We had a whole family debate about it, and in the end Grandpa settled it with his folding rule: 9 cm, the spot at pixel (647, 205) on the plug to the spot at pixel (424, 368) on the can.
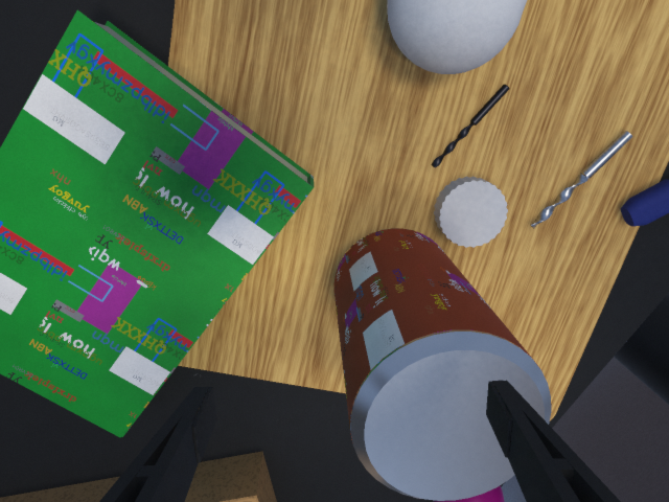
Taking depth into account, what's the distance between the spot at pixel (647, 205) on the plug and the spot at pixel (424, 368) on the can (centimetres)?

9 cm

